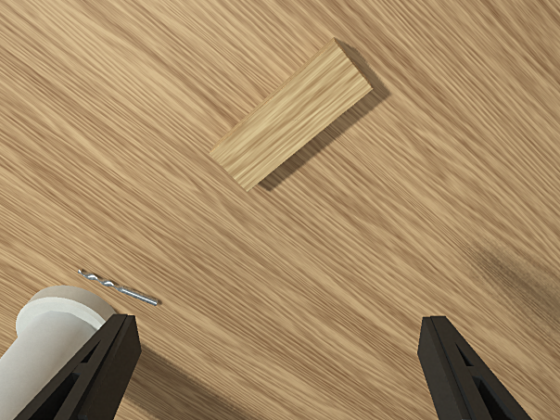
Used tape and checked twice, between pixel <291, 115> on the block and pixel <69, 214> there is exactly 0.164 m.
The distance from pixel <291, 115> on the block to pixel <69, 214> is 0.164 m.
